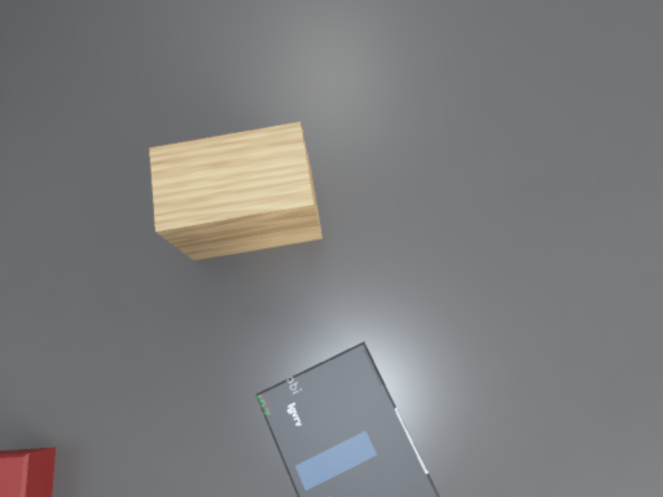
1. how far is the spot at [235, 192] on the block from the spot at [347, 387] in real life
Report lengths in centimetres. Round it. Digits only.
10
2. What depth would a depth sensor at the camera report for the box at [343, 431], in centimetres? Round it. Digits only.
15
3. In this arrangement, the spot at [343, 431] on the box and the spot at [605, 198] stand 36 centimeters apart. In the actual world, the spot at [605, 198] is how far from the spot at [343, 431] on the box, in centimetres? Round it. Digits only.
36
